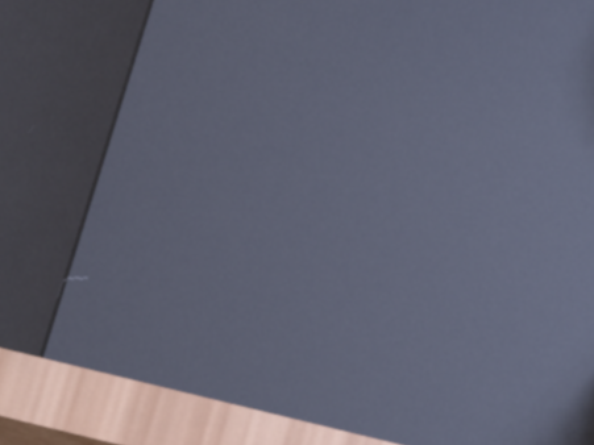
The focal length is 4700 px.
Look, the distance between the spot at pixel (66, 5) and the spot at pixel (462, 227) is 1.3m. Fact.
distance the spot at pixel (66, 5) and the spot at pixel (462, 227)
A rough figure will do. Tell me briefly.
According to the information above, 1.3m.
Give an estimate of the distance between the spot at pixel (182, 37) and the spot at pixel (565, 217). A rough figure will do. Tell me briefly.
I get 0.2m.
